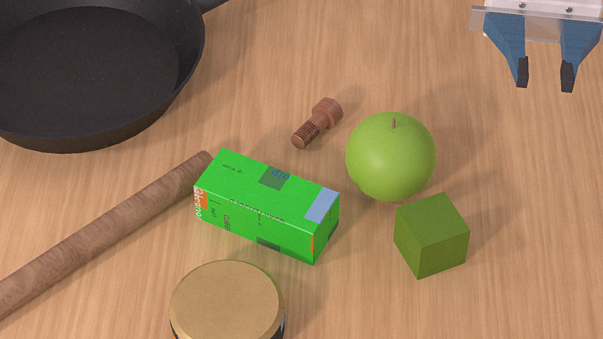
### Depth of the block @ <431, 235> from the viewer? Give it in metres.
The camera is 0.872 m from the block @ <431, 235>.

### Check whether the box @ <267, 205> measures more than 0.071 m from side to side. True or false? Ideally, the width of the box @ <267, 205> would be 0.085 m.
false

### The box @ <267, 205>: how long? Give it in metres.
Maybe 0.115 m.

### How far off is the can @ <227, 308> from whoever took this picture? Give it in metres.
I'd say 0.839 m.

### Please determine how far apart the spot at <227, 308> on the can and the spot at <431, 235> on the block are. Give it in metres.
Somewhere around 0.165 m.

